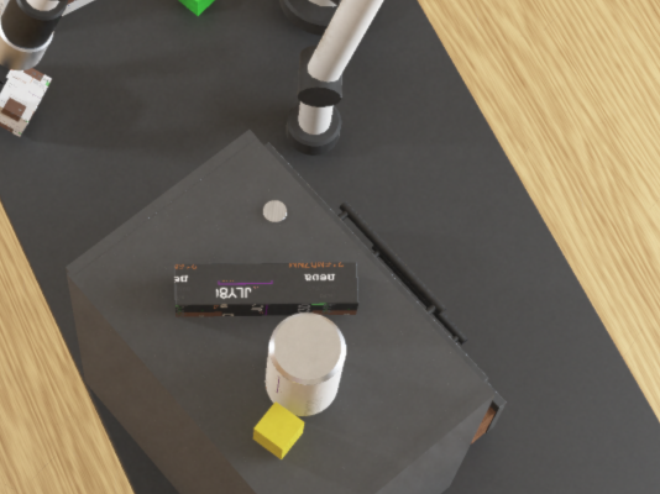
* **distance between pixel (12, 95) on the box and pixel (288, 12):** 0.4 m.
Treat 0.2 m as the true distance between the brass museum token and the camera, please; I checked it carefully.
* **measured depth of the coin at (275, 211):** 1.9 m.
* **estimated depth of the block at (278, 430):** 1.8 m.
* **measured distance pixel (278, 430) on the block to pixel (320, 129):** 0.6 m.
